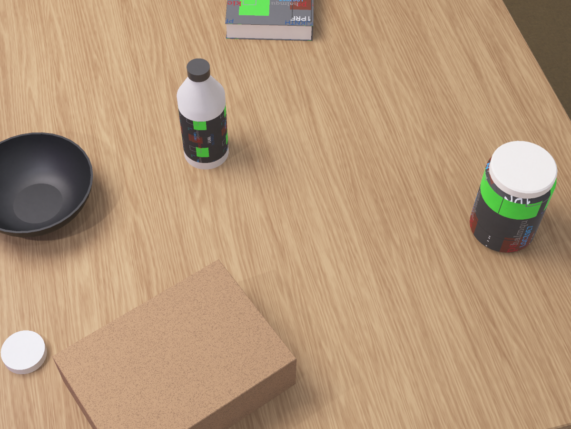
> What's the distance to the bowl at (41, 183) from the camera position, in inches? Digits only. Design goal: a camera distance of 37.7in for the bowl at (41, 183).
50.4
